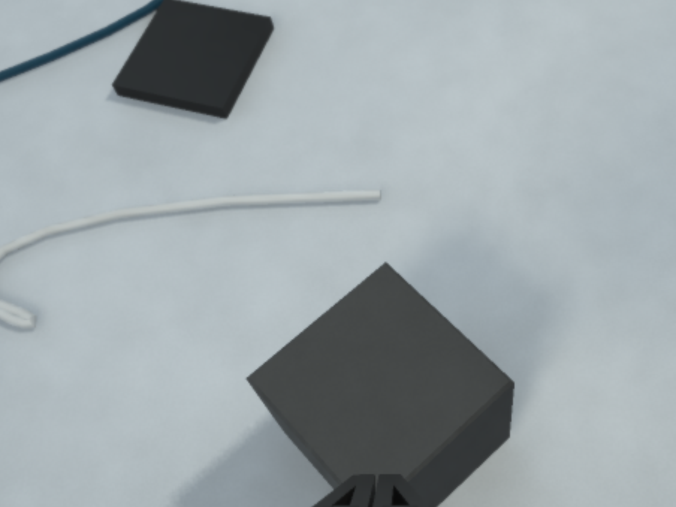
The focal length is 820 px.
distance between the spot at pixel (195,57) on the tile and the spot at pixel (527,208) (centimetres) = 14
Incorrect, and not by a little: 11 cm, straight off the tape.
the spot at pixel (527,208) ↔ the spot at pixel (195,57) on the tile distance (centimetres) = 11
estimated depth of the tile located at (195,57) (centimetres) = 25
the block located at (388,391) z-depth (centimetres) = 15
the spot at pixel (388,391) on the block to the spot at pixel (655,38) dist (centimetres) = 15
